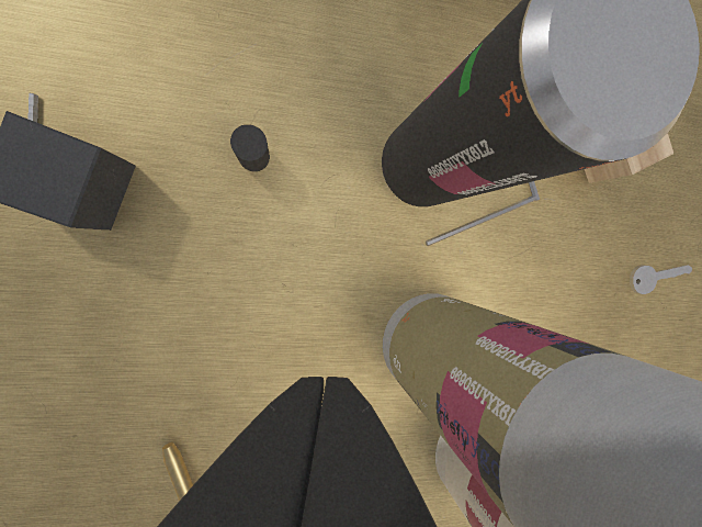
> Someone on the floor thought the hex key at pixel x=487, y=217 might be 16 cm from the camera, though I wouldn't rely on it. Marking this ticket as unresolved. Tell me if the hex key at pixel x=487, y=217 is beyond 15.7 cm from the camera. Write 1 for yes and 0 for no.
1
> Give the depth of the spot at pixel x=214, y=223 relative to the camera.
19.6 cm.
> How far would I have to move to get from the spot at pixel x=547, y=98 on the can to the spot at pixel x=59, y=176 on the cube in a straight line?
18.5 cm.
